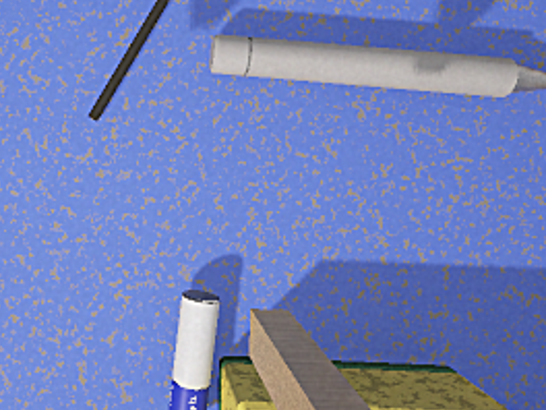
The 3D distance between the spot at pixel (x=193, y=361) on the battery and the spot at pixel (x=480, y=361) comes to 114 mm.
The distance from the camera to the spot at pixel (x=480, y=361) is 246 mm.
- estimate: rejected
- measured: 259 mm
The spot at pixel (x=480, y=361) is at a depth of 259 mm.
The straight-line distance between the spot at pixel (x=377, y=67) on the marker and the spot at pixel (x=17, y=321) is 177 mm.
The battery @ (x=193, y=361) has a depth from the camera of 213 mm.
